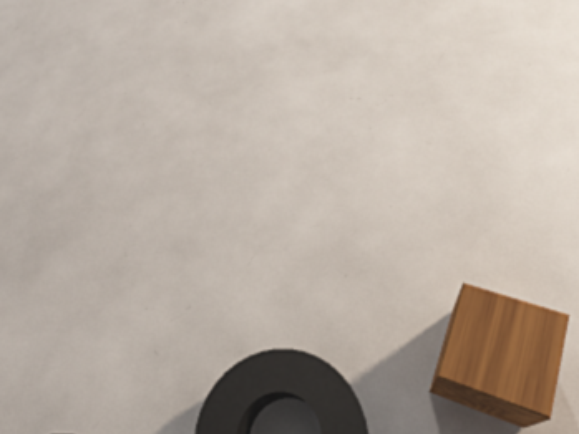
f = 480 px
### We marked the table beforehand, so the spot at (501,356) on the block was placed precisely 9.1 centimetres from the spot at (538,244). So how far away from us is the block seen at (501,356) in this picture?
approx. 19.5 centimetres

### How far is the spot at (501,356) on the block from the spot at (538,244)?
9.1 centimetres

